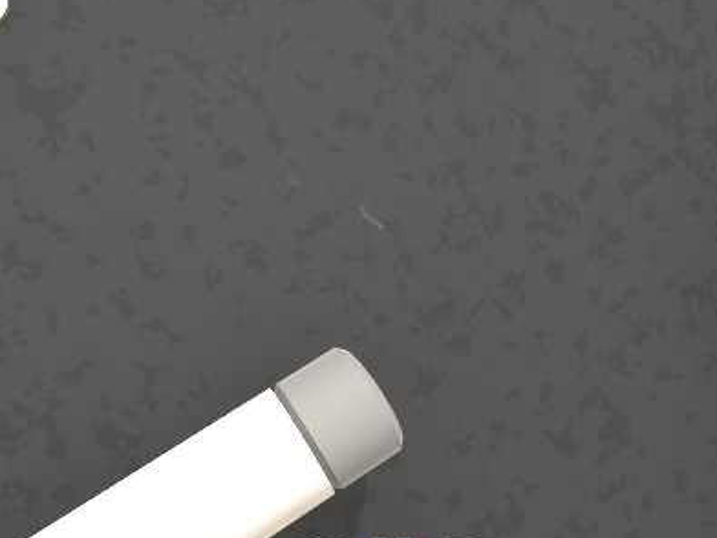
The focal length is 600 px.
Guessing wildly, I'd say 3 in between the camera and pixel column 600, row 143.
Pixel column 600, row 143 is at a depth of 4 in.
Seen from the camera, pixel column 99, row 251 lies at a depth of 3 in.
